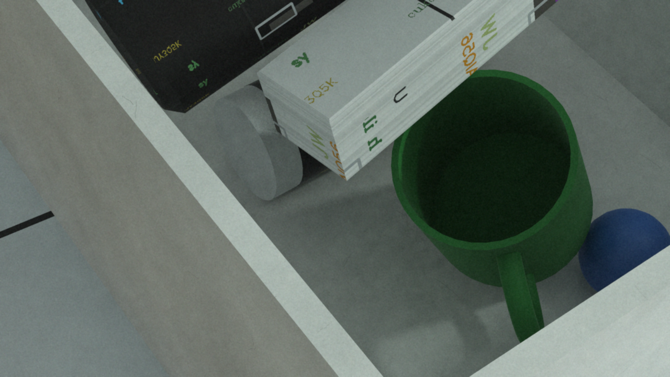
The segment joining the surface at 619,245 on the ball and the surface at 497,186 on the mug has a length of 0.063 m.
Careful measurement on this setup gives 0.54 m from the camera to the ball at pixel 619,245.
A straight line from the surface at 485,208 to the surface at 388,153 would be 0.071 m long.
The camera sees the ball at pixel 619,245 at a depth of 0.54 m.
